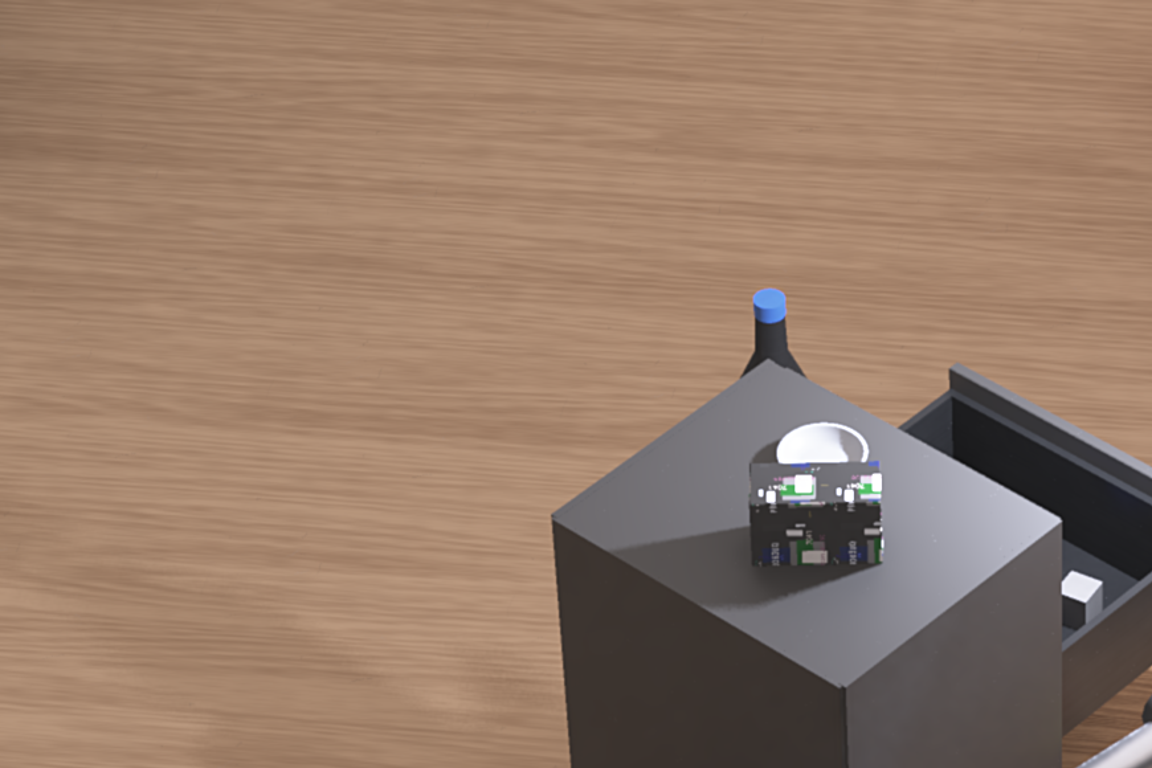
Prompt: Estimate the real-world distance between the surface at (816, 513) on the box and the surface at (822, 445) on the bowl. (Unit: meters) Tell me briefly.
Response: Around 0.16 m.

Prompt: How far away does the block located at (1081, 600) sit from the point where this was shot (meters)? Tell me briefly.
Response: The camera is 5.23 m from the block located at (1081, 600).

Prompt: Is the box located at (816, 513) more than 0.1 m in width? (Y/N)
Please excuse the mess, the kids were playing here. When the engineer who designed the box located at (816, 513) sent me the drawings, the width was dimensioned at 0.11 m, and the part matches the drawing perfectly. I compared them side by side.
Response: Y.

